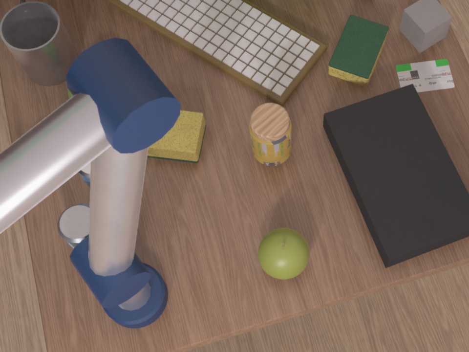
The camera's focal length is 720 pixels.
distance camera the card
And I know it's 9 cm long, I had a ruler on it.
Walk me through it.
Physical size ≈ 9.0 cm (as stated)
Opposite edges: (399, 80), (450, 73)
Size in the image = √((450 − 399)² + (80 − 73)²) = 51 px
Depth = focal length × physical size / size in the image = 720 × 9.0 / 51 = 127.1 cm
